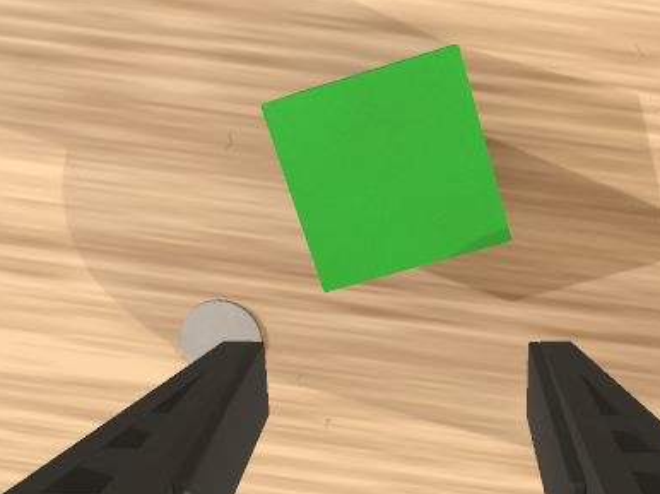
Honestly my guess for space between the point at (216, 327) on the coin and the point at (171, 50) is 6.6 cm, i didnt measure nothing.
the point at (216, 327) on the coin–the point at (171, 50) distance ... 8.4 cm
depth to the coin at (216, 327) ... 23.5 cm
